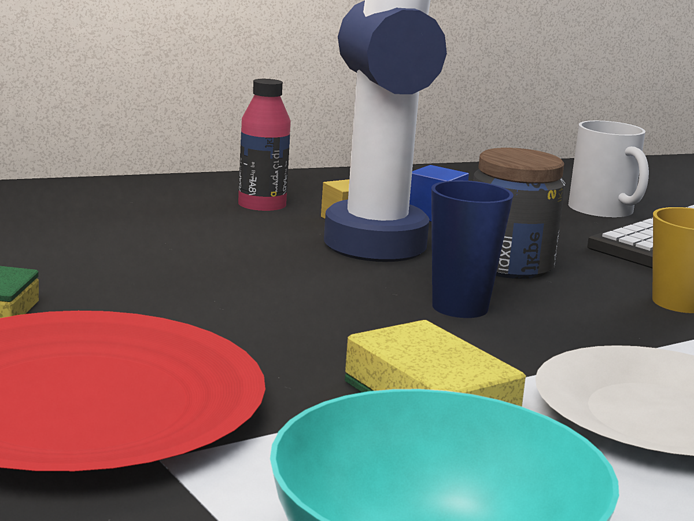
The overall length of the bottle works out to 13 cm.
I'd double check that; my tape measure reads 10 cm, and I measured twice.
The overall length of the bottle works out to 10 cm.
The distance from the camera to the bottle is 92 cm.
